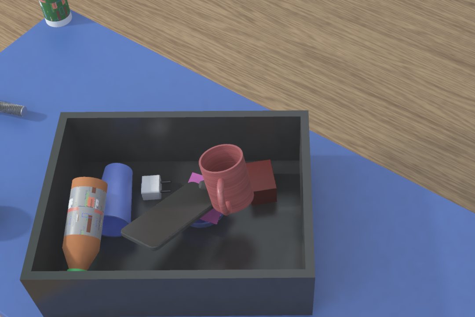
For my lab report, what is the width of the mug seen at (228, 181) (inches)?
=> I'd say 2.5 inches.
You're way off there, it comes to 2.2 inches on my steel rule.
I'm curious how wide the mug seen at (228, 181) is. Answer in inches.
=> 2.2 inches wide.
